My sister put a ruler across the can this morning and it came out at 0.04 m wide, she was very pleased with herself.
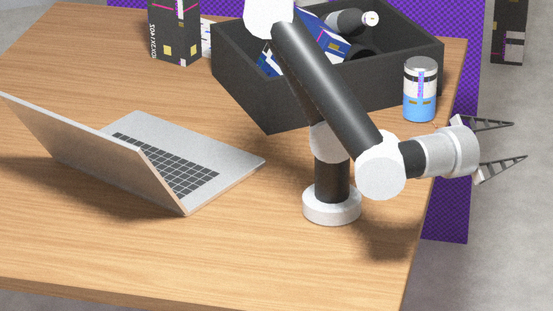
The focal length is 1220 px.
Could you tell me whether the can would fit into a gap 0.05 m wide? yes
